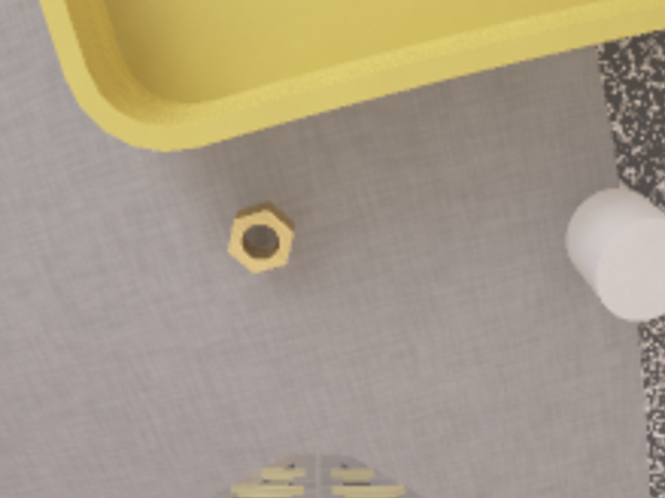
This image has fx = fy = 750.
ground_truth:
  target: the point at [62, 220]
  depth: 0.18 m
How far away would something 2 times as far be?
0.36 m
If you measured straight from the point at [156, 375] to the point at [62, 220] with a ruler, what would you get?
0.048 m
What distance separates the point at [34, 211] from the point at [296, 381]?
0.081 m
